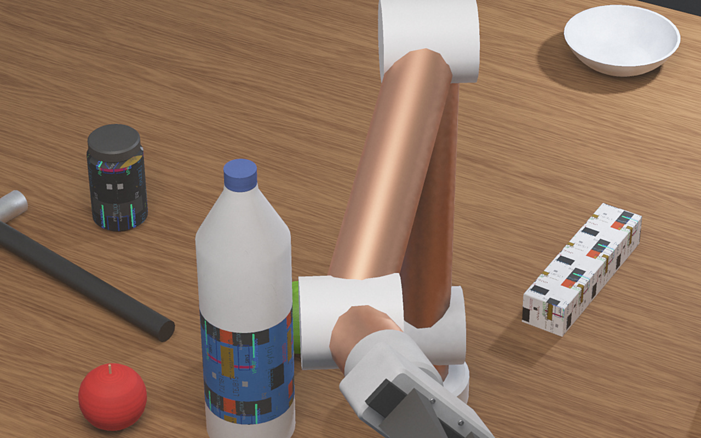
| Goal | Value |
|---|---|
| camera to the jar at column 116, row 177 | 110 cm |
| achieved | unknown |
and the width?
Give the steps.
Distance ≈ 227.5 cm
Edges: (88, 180), (144, 175)
Size in the image = sqrt((144 - 88)^2 + (180 - 175)^2) = 56 px
Focal length ≈ 2080 px
Physical size = distance * size in the image / focal length = 227.5 * 56 / 2080 = 6.1 cm
